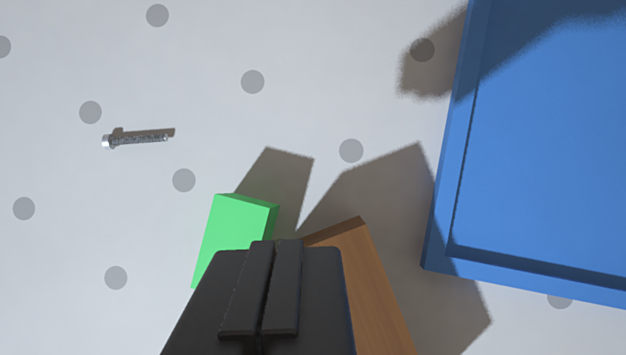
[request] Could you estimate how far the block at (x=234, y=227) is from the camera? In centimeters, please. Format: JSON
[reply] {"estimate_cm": 16.8}
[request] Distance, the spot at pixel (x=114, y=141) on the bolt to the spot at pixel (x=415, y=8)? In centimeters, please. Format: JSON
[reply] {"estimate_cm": 15.8}
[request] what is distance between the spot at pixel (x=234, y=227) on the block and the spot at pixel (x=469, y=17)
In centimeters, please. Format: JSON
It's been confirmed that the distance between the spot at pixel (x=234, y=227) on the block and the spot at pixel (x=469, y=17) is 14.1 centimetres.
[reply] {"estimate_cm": 14.1}
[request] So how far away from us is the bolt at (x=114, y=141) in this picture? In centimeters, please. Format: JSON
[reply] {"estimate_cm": 19.7}
